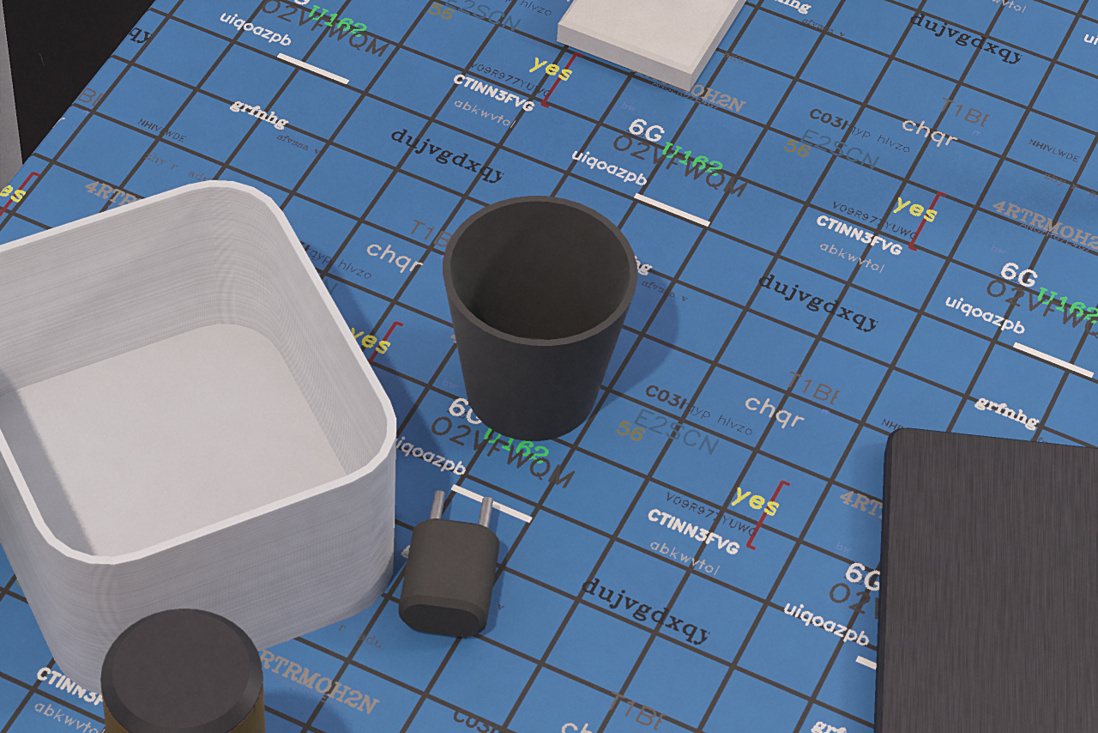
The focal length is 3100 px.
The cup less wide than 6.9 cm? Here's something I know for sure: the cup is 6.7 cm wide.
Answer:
yes
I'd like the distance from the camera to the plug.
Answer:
The depth is 111.8 cm.
